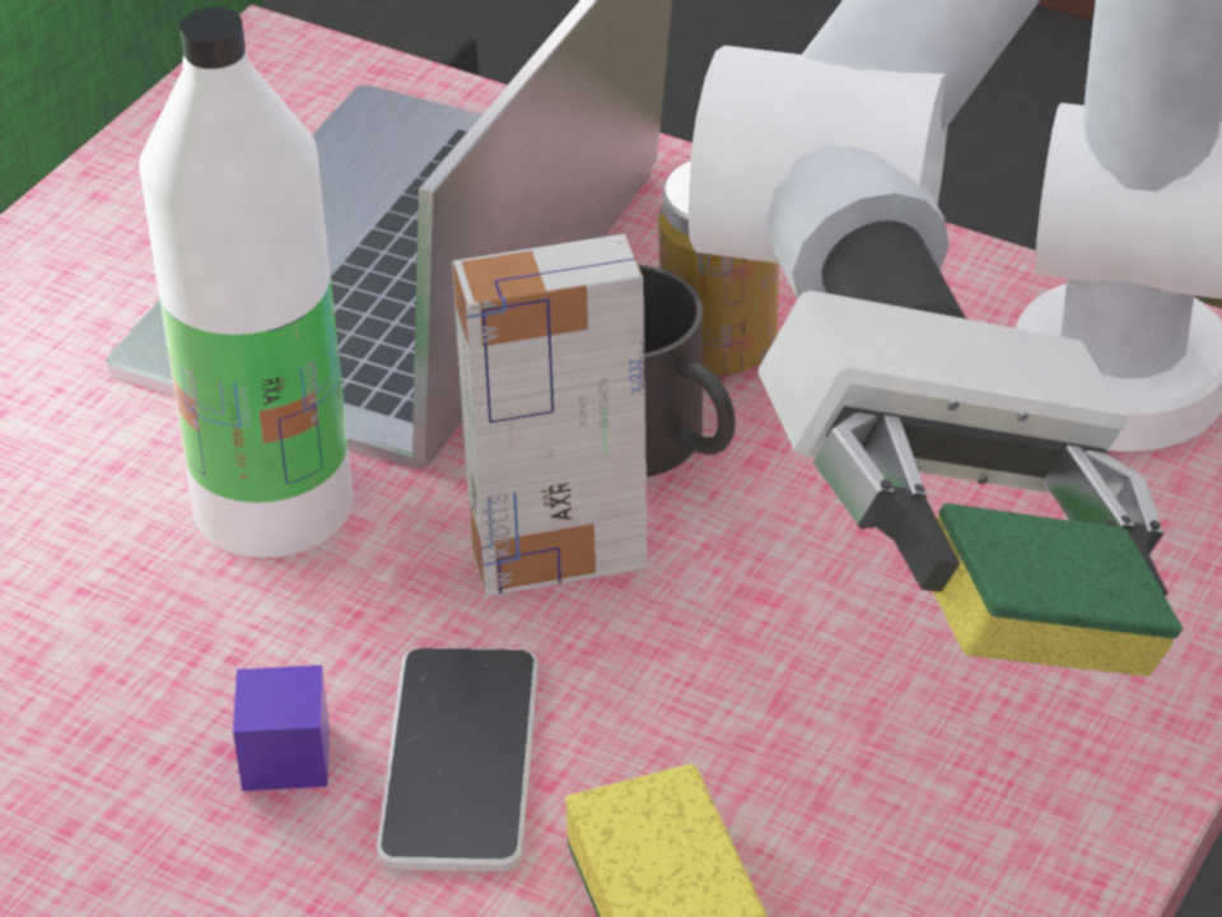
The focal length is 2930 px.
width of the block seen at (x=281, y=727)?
Close to 1.8 inches.
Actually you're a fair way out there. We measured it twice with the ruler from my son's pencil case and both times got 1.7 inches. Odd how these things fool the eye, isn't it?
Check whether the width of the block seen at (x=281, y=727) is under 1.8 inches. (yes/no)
Yes.
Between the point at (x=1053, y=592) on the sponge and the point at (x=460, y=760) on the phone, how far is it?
16.2 inches
